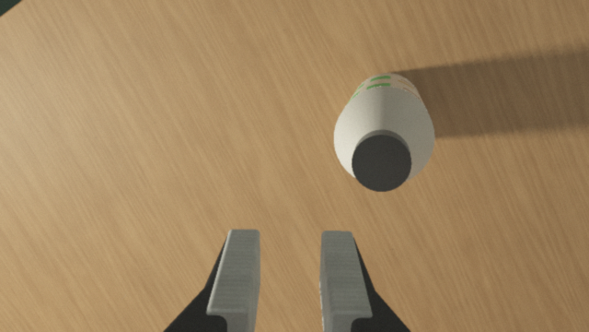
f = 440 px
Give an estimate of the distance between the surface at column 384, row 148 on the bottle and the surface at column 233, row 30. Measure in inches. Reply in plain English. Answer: About 9.5 in, straight-line.
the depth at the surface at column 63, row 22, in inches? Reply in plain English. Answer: 17.4 in or so.
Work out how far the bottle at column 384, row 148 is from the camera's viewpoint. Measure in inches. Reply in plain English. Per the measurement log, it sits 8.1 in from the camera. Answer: Depth: 8.1 in.
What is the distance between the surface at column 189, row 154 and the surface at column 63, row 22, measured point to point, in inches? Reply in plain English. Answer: I get 6.6 in.
